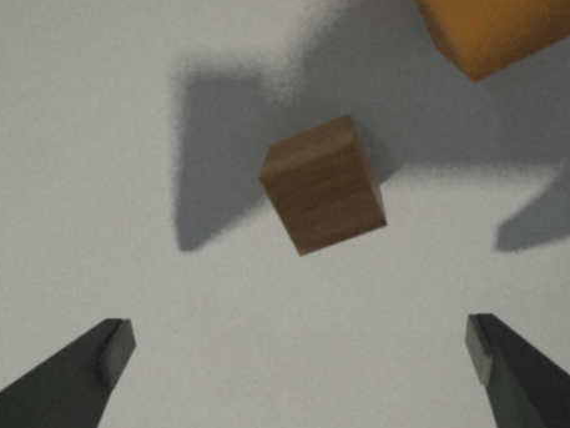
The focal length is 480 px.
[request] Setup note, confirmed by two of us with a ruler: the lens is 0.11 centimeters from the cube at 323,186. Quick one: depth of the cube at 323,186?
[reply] It looks closer to 13.2 centimeters, so I'd double-check that 0.11 centimeters.
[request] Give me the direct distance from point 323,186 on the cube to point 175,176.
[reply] ~5.9 centimeters.
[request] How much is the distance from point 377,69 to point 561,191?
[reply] ~7.6 centimeters.
